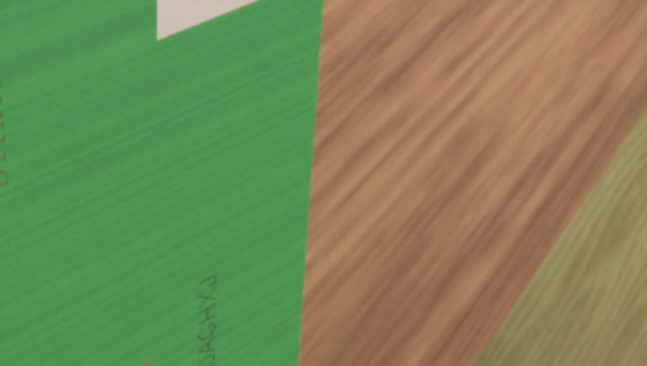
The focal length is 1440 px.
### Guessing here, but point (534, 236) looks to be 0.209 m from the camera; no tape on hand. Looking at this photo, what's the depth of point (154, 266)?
0.21 m

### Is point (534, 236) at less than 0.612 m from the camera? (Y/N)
Y

